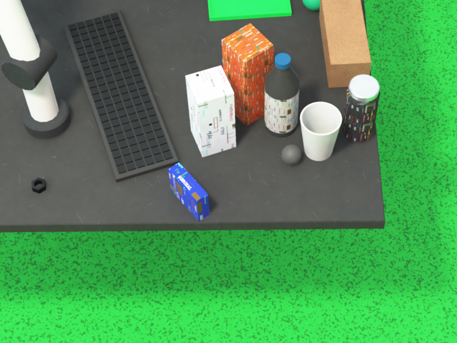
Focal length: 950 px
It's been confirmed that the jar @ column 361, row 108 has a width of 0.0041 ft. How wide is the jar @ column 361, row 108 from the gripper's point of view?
It looks closer to 0.2 ft, so I'd double-check that 0.0041 ft.
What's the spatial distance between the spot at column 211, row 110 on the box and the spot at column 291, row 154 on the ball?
0.6 ft.
